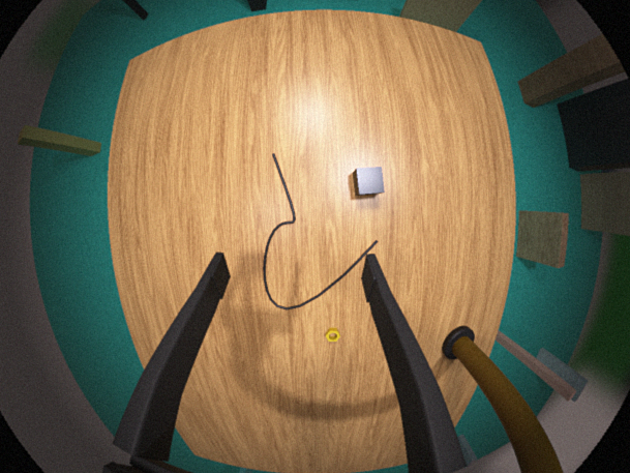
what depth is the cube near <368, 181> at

I'd estimate 0.341 m.

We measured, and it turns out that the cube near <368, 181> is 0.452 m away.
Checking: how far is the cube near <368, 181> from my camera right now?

That's 0.452 m.

